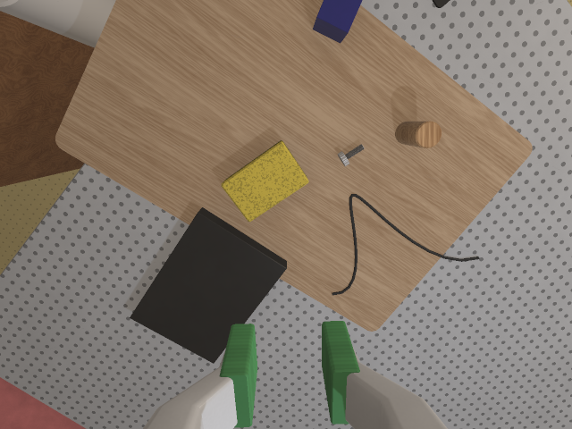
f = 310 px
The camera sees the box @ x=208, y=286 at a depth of 432 millimeters.
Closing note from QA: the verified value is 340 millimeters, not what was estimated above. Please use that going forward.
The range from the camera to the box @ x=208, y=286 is 340 millimeters.
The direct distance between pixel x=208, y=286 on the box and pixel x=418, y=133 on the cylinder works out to 257 millimeters.
